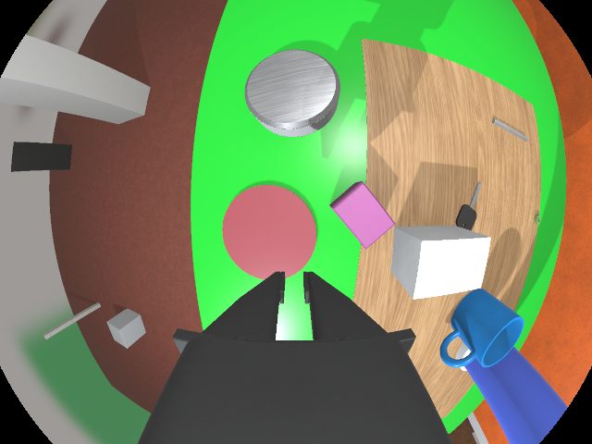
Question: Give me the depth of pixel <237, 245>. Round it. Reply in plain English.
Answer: Estimated at 21 cm.

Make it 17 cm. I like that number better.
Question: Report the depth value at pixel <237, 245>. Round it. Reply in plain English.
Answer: Its depth is about 21 cm.

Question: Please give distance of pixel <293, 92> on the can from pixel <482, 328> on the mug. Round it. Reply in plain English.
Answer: My estimate is 30 cm.

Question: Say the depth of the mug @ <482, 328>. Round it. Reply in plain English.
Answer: Roughly 13 cm.

